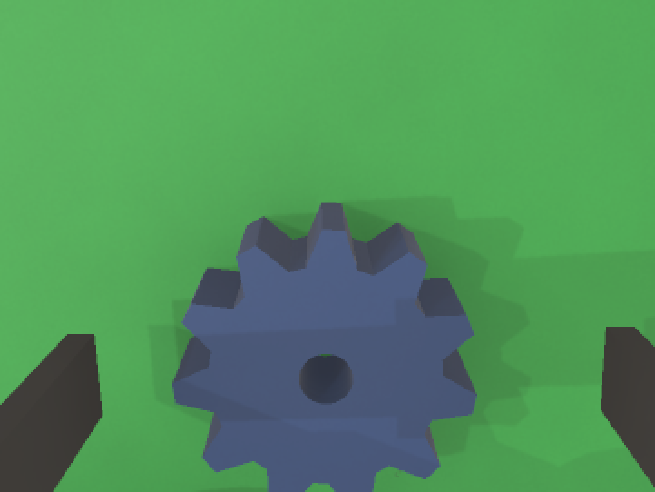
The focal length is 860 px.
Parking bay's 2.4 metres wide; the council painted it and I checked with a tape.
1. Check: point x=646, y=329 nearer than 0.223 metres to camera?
yes
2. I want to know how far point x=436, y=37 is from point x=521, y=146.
about 0.026 metres
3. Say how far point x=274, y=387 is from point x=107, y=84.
about 0.064 metres
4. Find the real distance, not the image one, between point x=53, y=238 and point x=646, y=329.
about 0.12 metres
